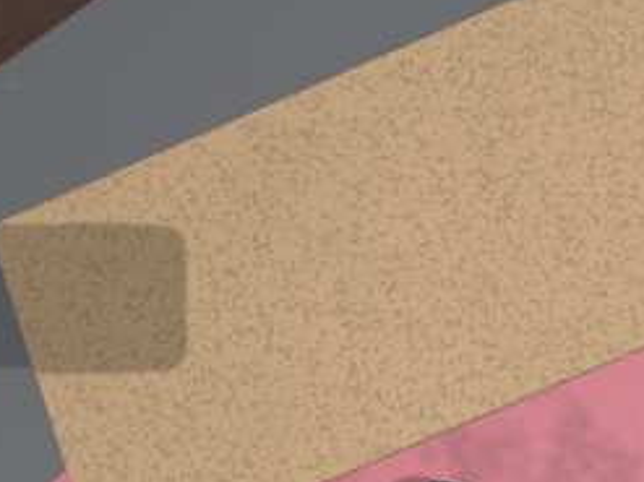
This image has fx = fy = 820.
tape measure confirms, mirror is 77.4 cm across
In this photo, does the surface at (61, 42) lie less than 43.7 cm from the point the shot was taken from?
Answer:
Yes
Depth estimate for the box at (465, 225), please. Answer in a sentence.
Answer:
Its depth is about 21.1 cm.
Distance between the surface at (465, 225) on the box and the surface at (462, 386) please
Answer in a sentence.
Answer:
It comes to 4.2 cm.
